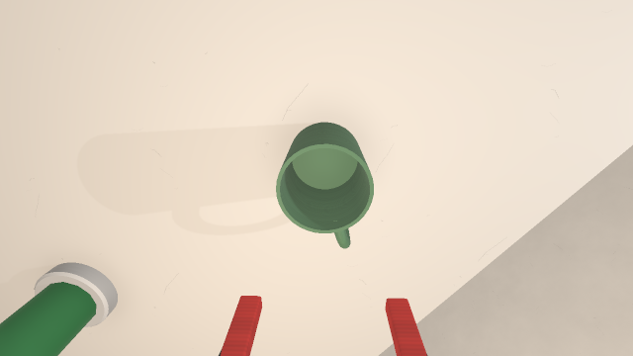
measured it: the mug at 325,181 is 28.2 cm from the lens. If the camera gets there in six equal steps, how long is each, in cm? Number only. 4.7
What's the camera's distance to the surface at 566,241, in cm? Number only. 53.1
